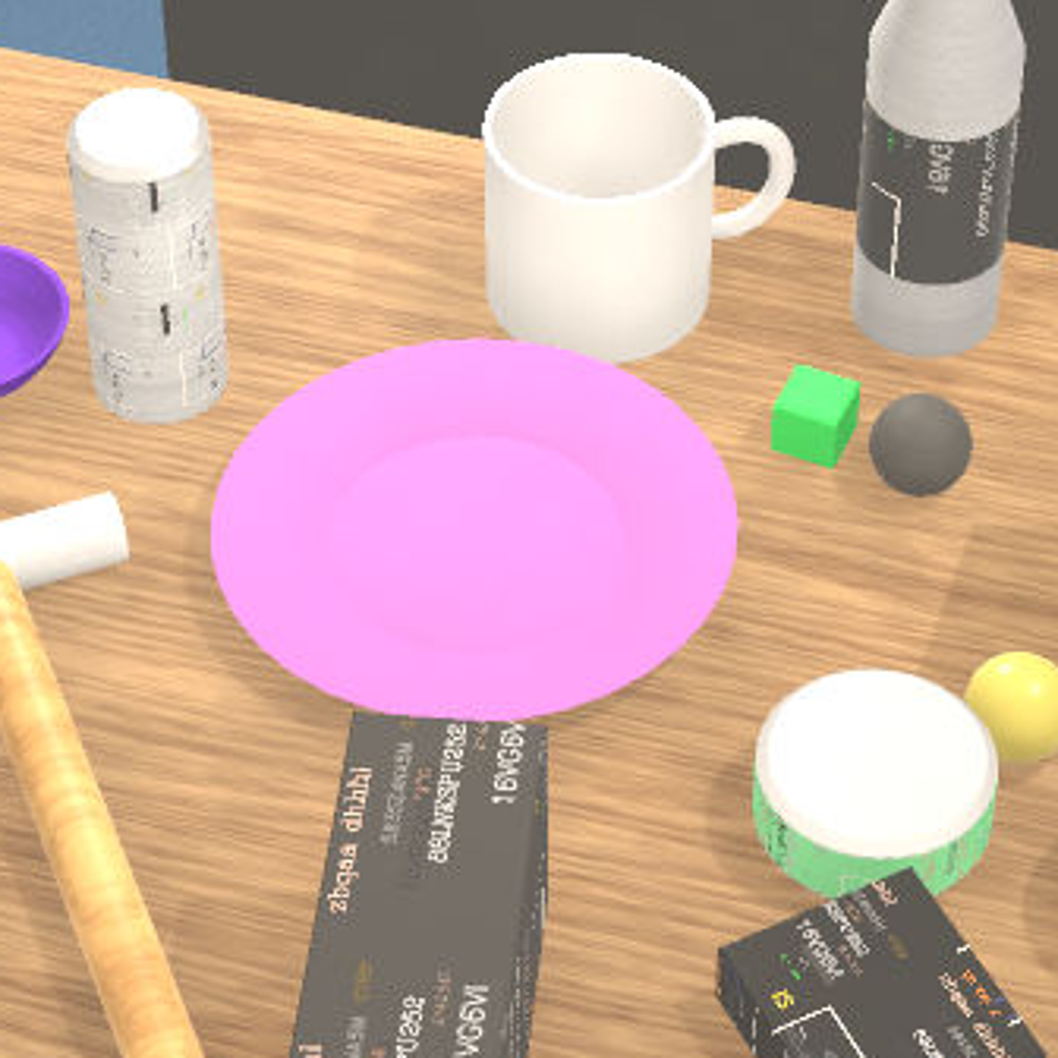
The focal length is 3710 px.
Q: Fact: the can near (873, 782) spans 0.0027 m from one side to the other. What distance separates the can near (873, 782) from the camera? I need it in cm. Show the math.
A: 0.0027 m can't be right, so I'll go by the picture.
Actual size: about 8.4 cm
Opposite edges: (754, 784), (996, 784)
Apparent size = 996 - 754 = 242 px
Depth = focal length * actual size / apparent size = 3710 * 8.4 / 242 = 128.8 cm
